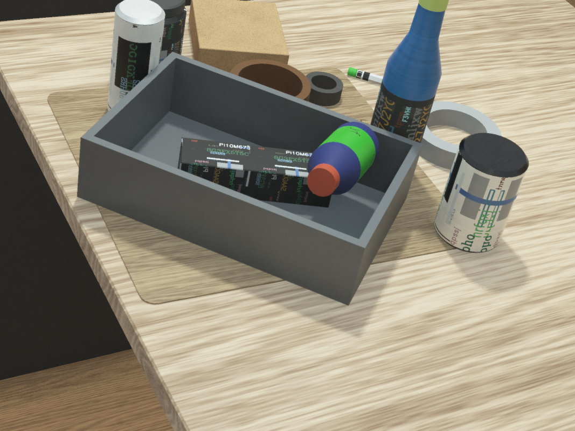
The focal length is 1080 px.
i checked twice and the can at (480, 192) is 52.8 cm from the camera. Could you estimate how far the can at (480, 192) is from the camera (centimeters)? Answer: 52.8 cm
